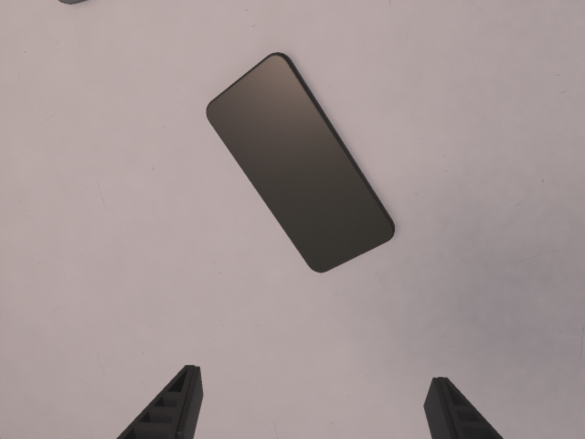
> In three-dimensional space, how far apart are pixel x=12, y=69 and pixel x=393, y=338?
Around 35.9 cm
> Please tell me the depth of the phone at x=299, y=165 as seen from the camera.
Around 28.4 cm
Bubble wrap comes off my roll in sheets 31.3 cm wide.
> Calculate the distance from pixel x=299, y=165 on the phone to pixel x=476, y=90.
Around 11.7 cm
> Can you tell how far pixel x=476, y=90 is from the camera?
Around 24.8 cm
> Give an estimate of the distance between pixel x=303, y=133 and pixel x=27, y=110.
Around 22.7 cm
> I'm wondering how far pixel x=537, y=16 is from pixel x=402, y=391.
Around 27.5 cm
